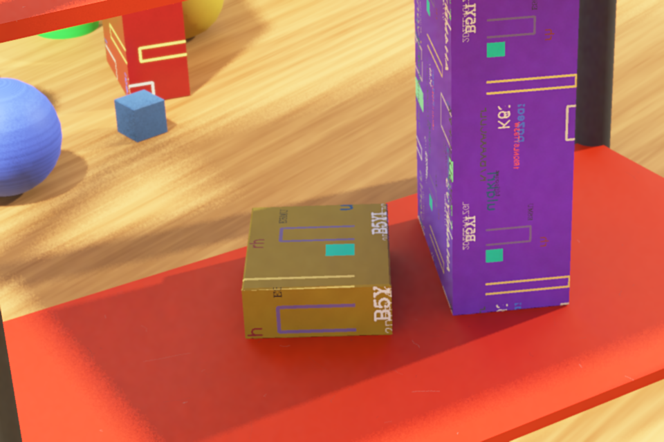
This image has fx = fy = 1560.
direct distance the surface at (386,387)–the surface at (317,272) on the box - 7 cm
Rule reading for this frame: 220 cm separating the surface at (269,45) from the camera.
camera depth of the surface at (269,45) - 220 cm
